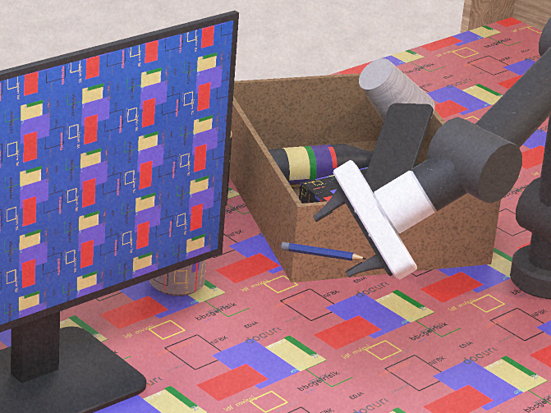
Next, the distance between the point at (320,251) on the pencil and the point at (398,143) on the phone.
0.46 meters.
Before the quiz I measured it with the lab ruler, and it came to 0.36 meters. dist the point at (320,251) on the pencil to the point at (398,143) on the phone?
0.36 meters.
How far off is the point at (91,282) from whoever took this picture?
1.79 meters.
